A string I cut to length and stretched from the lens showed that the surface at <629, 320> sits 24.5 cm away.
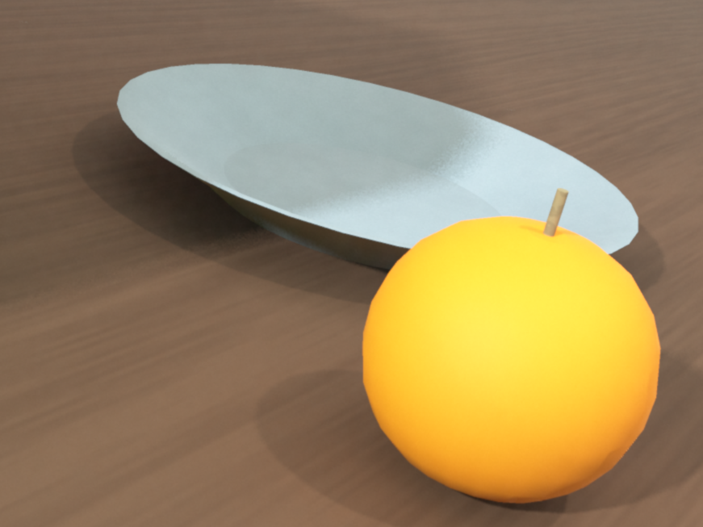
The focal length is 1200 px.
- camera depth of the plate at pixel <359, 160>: 46.5 cm.
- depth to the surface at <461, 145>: 48.5 cm.
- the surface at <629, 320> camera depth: 24.5 cm.
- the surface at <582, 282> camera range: 24.3 cm.
